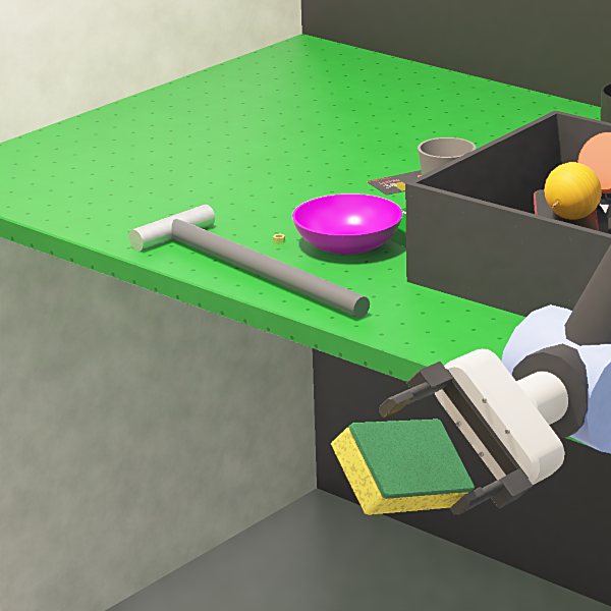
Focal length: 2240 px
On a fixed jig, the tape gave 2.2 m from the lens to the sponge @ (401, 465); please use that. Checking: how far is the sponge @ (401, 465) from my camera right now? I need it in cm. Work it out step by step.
Distance ≈ 220.0 cm (from the question)
No estimate is needed, so the answer is 220.0 cm.
